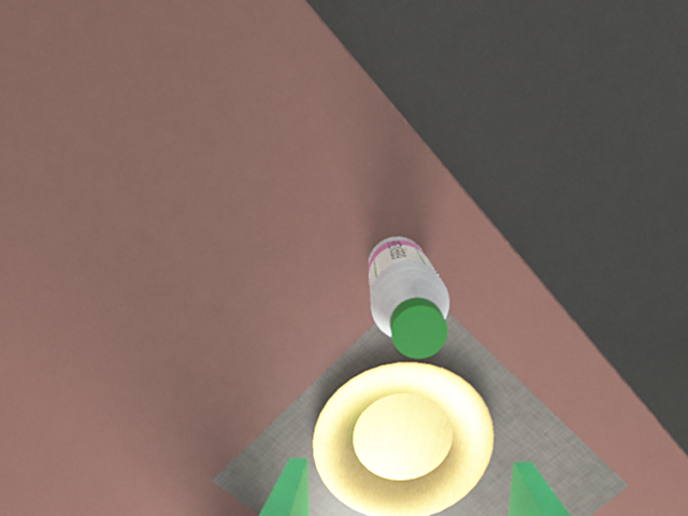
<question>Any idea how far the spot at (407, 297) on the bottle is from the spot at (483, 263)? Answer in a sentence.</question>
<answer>Measured point to point, the spot at (407, 297) on the bottle and the spot at (483, 263) are 14.5 cm apart.</answer>
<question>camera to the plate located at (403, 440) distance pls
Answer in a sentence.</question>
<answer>The plate located at (403, 440) is at a depth of 38.5 cm.</answer>
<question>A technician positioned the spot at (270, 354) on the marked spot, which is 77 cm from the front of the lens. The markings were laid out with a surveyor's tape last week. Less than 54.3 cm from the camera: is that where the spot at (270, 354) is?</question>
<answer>No</answer>
